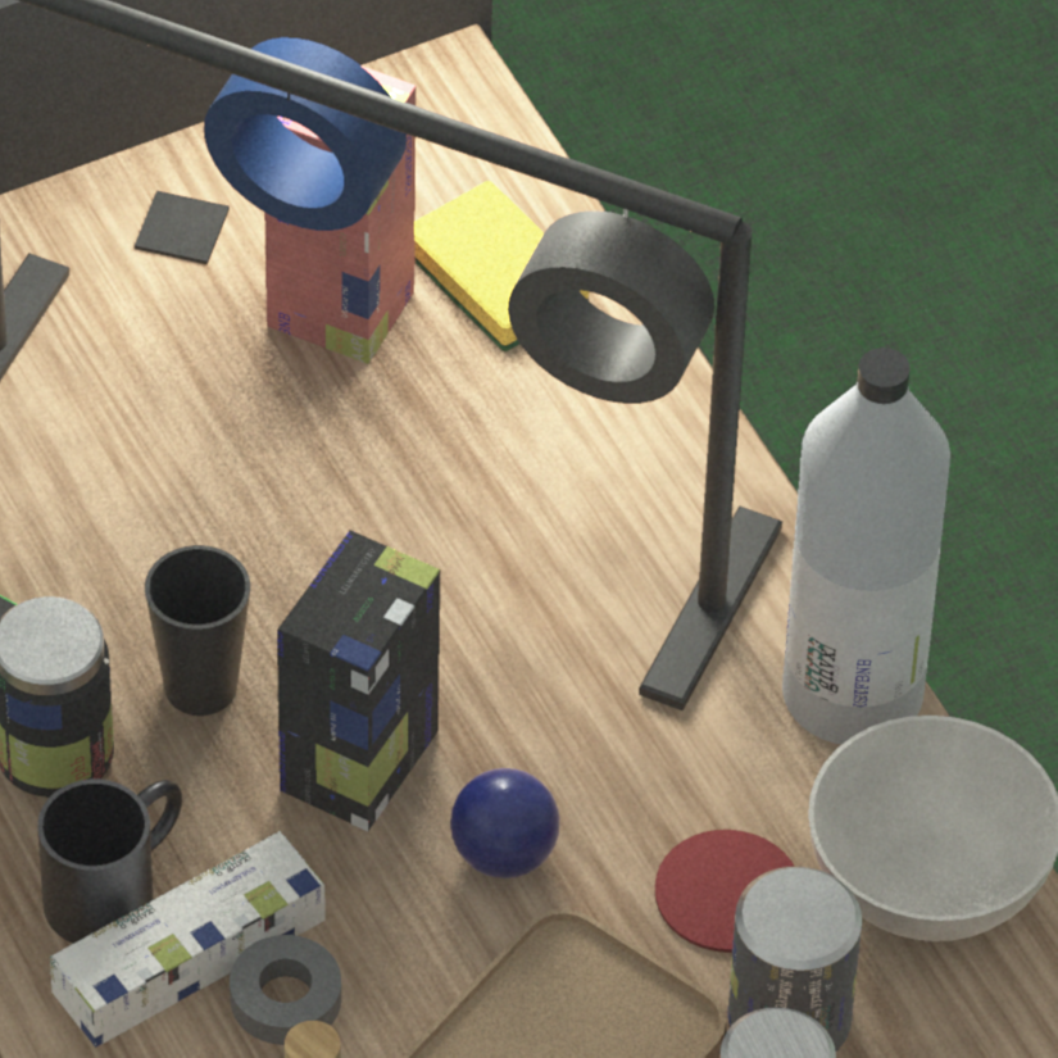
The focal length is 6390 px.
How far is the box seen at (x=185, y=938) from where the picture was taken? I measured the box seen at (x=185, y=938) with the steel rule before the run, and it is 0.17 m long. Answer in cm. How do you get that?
Actual span ≈ 17.0 cm, as given
Edge pixels: (65, 1006), (311, 869)
Span in pixels = √((311 − 65)² + (1006 − 869)²) = 282 px
Depth = focal length × actual span ÷ span in pixels = 6390 × 17.0 ÷ 282 = 385.2 cm
